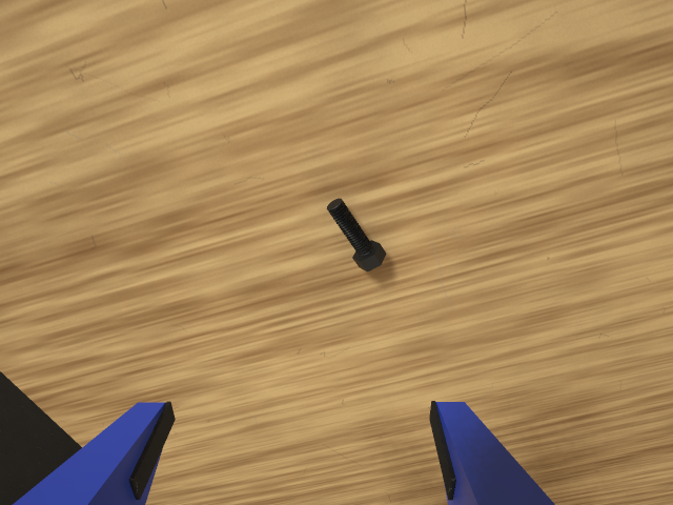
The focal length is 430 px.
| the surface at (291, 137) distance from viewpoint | 17.1 cm |
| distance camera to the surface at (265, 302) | 21.6 cm |
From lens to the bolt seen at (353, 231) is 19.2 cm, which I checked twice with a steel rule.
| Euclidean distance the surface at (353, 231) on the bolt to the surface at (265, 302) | 6.7 cm |
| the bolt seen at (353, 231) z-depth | 19.2 cm |
